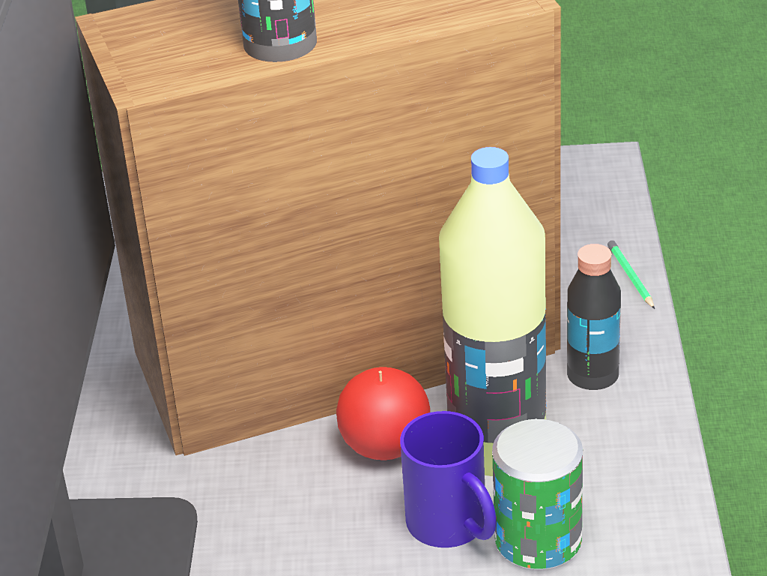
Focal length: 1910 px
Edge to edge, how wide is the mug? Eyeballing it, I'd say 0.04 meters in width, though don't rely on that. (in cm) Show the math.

Depth ≈ 160.3 cm
Edge pixels: (403, 485), (483, 473)
Span in the image = √((483 - 403)² + (485 - 473)²) = 81 px
Physical span = depth · span in the image / focal length = 160.3 · 81 / 1910 = 6.8 cm
